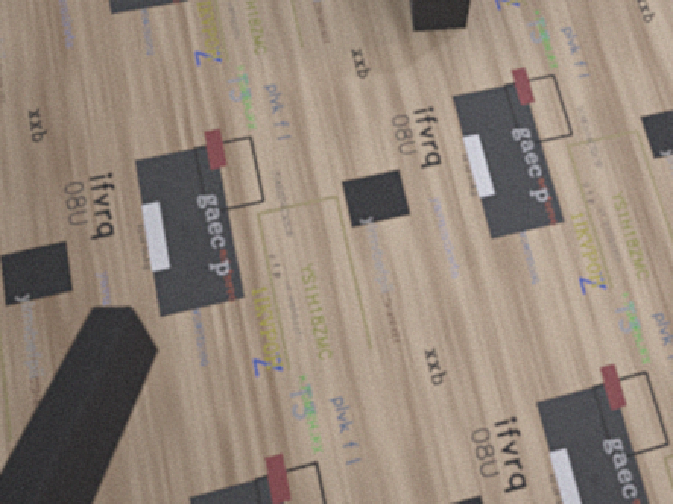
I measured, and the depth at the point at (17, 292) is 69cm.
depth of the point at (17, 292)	69cm
